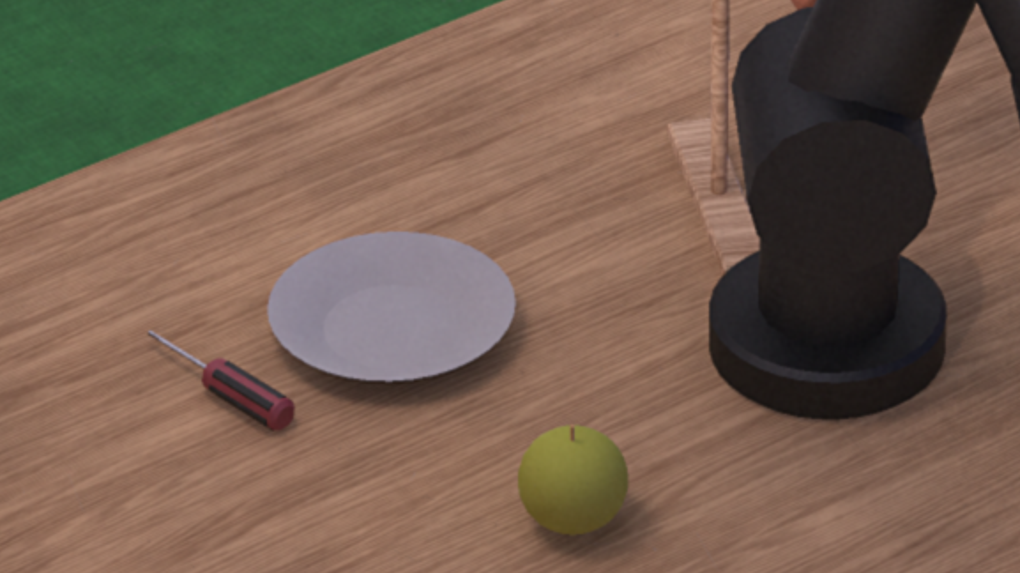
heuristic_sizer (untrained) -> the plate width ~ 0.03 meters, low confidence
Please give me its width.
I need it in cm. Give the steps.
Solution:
Depth ≈ 281.9 cm
Opposite edges: (269, 305), (513, 305)
Span in pixels = 513 − 269 = 244 px
Focal length ≈ 4690 px
Actual span = depth × span in pixels ÷ focal length = 281.9 × 244 ÷ 4690 = 14.7 cm
